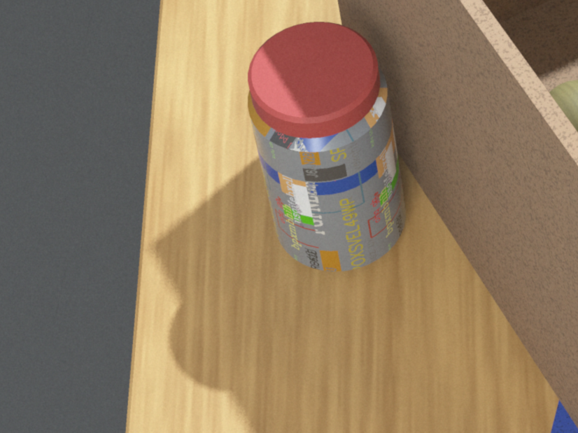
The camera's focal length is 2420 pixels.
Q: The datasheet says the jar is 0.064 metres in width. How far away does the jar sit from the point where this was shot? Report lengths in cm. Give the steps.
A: True size ≈ 6.4 cm (given)
Edge pixels: (259, 161), (393, 131)
Size in pixels = sqrt((393 - 259)^2 + (161 - 131)^2) = 137 px
Distance from the camera = focal length * true size / size in pixels = 2420 * 6.4 / 137 = 113.1 cm
